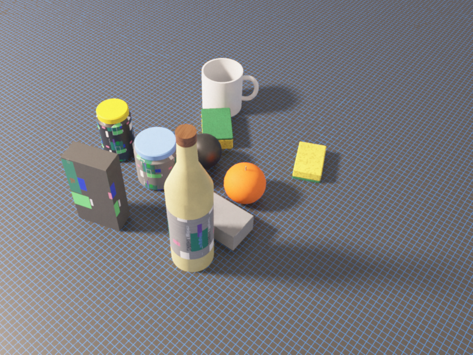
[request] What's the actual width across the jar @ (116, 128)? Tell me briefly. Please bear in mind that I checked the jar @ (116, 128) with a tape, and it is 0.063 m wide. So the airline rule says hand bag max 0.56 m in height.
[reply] Based on your figure, 0.063 m.
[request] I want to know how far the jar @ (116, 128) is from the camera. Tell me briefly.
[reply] Depth: 0.979 m.
